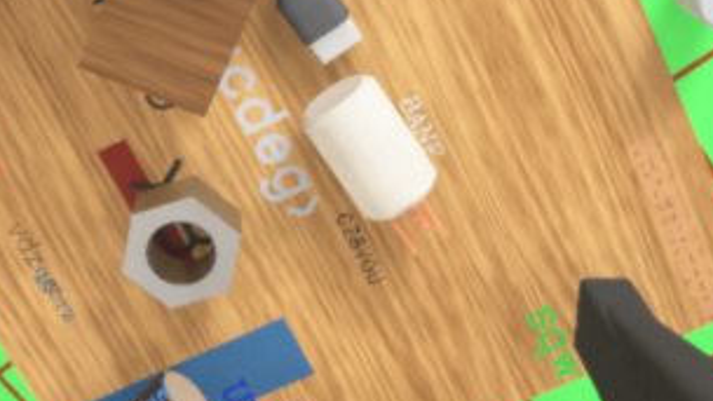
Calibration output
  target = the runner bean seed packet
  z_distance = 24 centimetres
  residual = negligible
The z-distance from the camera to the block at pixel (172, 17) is 36.1 centimetres.
